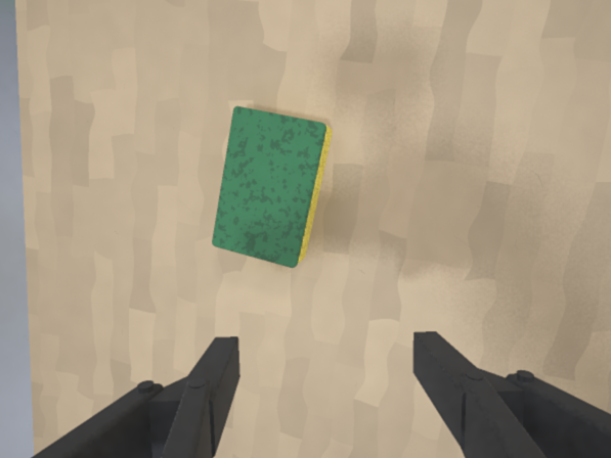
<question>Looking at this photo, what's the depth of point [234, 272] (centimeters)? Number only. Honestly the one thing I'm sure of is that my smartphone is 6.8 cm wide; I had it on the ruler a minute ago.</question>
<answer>25.6</answer>
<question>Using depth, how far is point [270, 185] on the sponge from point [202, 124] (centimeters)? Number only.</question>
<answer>7.5</answer>
